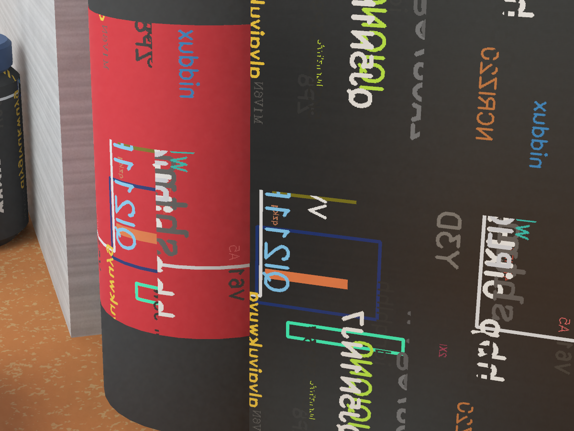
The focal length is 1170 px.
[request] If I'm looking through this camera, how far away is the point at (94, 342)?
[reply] 519 millimetres.
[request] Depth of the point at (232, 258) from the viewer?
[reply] 420 millimetres.
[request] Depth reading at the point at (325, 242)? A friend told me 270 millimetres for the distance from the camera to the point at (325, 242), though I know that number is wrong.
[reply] 295 millimetres.
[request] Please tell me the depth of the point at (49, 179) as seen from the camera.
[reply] 556 millimetres.
